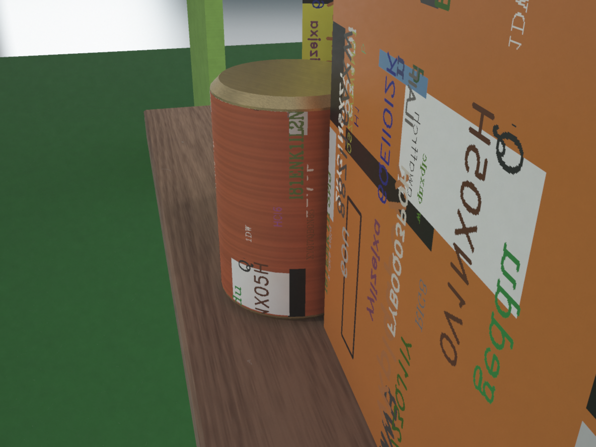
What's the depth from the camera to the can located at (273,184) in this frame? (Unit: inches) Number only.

10.5

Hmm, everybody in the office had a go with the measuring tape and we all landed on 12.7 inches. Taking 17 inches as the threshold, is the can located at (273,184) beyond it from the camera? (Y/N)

N

